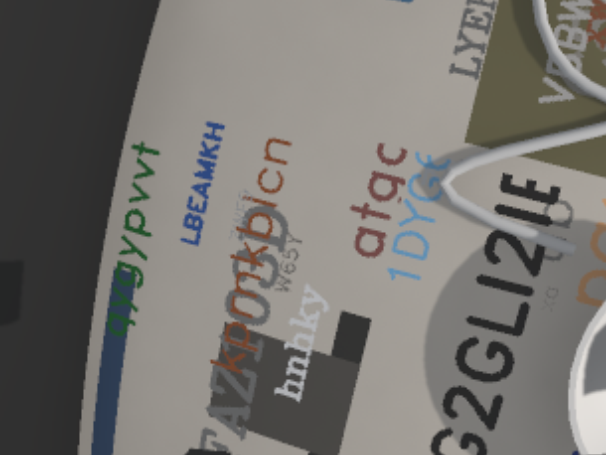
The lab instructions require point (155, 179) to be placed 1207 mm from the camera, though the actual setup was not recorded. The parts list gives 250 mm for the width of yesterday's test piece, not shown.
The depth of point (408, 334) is 295 mm.
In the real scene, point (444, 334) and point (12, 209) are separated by 204 mm, point to point.
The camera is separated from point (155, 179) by 333 mm.
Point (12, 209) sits 268 mm from the camera.
